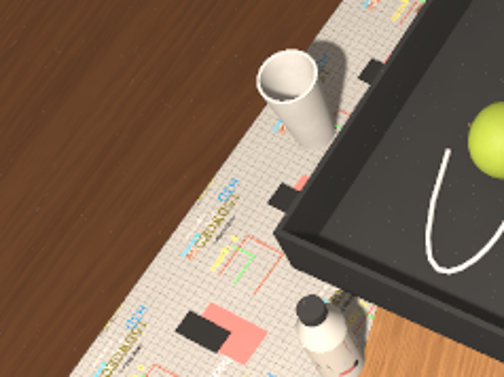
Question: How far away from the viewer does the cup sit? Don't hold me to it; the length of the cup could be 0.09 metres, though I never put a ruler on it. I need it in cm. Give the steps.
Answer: Physical size ≈ 10.7 cm
Edge pixels: (271, 56), (331, 136)
Size in the image = √((331 - 271)² + (136 - 56)²) = 100 px
Focal length ≈ 3570 px
Distance = focal length · physical size / size in the image = 3570 · 10.7 / 100 = 382.0 cm
